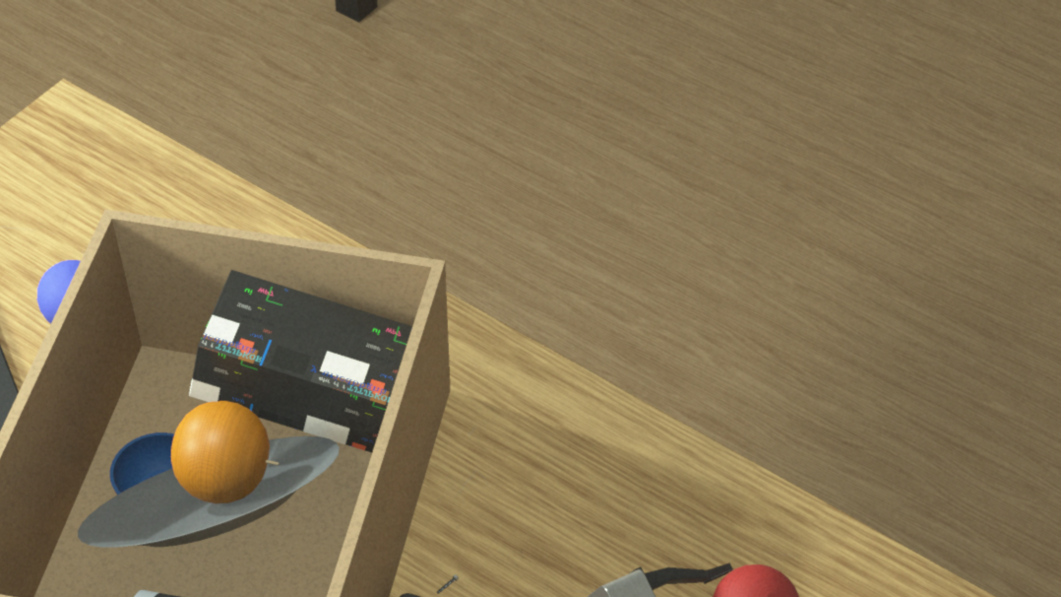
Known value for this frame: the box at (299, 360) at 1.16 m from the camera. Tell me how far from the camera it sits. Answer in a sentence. The depth is 1.16 m.
